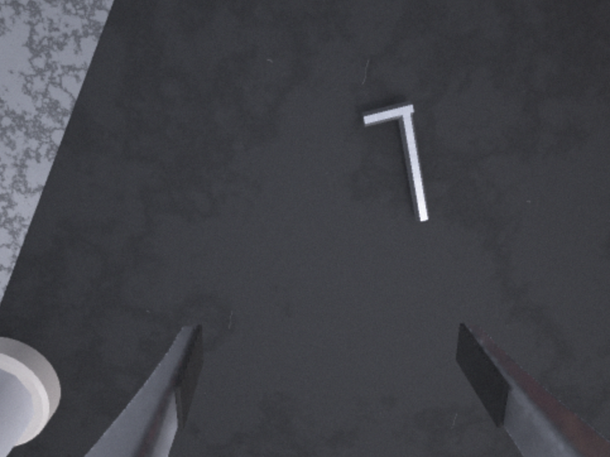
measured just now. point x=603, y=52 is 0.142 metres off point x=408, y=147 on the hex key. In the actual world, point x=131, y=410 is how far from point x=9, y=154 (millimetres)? 1335 mm.
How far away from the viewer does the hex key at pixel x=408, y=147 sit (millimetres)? 294 mm.
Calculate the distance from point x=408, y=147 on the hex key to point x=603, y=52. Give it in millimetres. 142 mm.
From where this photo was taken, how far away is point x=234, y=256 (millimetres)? 326 mm.
